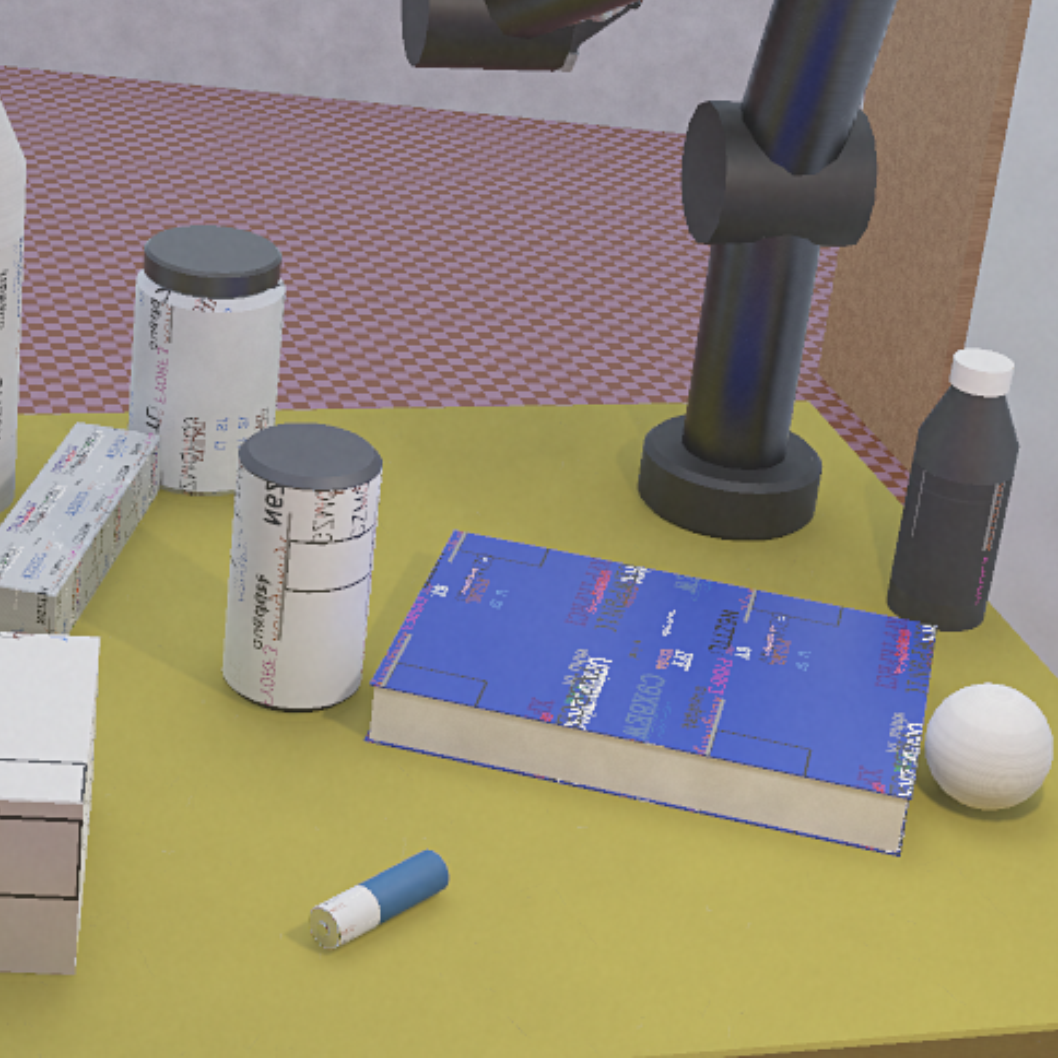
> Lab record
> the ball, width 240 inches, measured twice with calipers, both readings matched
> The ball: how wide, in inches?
That 240 inches doesn't fit this picture. I'd estimate 2.1 inches.
